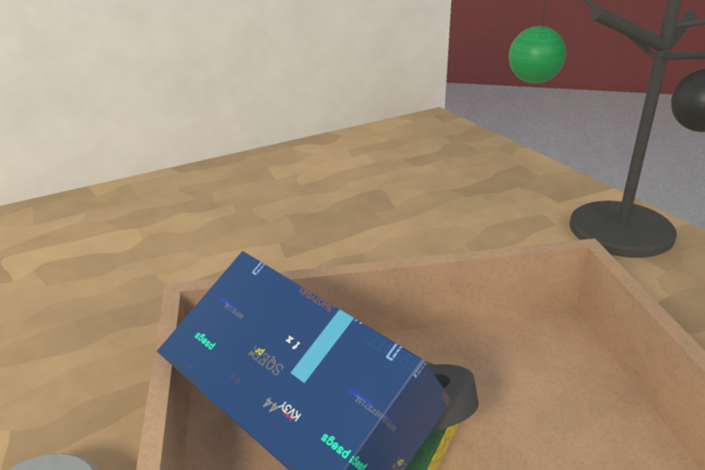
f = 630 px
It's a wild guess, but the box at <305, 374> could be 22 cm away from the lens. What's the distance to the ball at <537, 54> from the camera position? 73.1 cm.
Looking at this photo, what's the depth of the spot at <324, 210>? 81.4 cm.
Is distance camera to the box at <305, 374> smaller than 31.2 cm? No.
